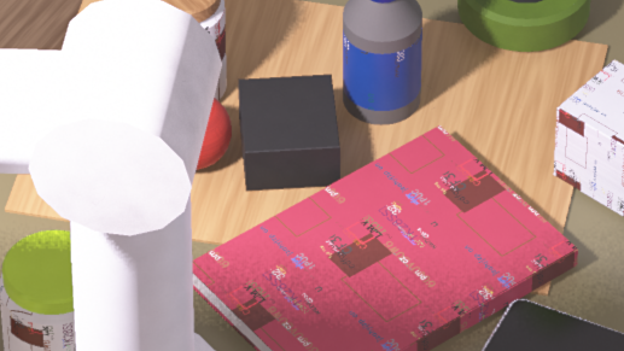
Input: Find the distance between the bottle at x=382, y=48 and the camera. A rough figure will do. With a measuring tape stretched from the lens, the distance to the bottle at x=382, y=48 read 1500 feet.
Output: I think there's been a mix-up: it looks like 10 feet, not 1500 feet.
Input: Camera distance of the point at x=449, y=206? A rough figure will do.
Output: 10 feet.
